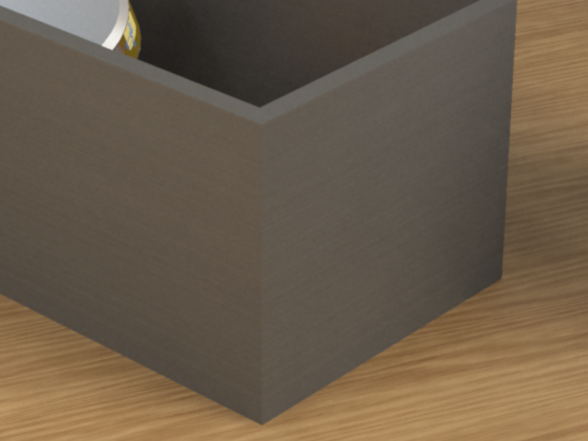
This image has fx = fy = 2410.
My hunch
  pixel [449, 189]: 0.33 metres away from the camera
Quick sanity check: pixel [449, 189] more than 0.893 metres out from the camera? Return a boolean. true
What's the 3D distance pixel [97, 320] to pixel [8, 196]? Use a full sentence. Pixel [97, 320] and pixel [8, 196] are 0.084 metres apart.
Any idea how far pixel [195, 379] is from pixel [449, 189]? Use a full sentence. Pixel [195, 379] and pixel [449, 189] are 0.17 metres apart.
